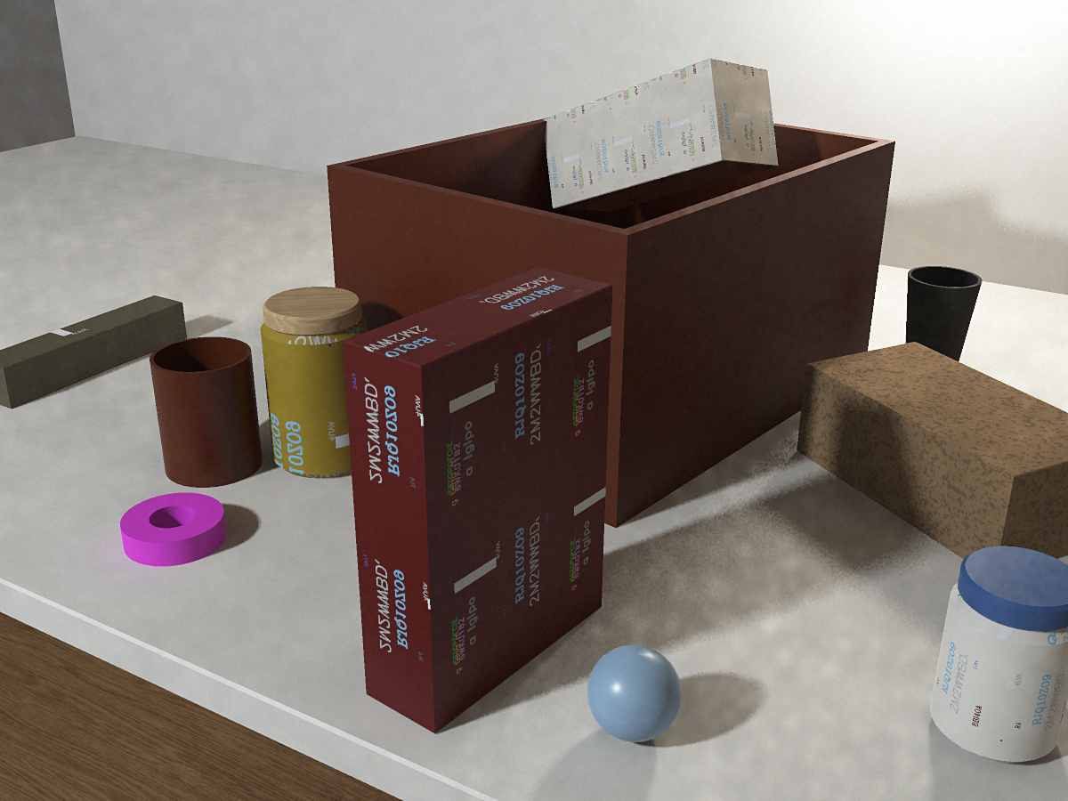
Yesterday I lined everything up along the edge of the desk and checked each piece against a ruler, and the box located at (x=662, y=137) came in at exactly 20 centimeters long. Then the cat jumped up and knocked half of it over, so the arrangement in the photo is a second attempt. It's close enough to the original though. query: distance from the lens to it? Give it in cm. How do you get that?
Physical size ≈ 20.0 cm (as stated)
Edges: (548, 164), (771, 104)
Size in pixels = √((771 - 548)² + (164 - 104)²) = 231 px
Focal length ≈ 1160 px
Distance from the camera = focal length × physical size / size in pixels = 1160 × 20.0 / 231 = 100.4 cm
